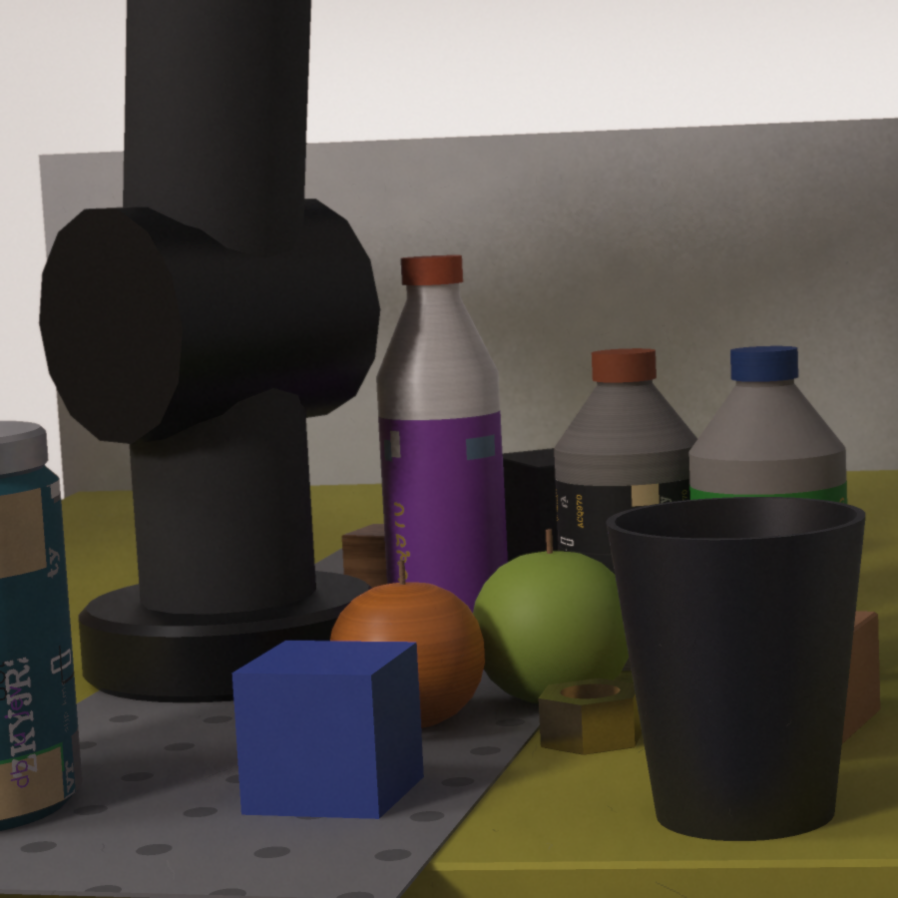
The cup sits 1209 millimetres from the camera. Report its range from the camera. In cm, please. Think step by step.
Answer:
Distance ≈ 120.9 cm, as given
So the depth is 120.9 cm.
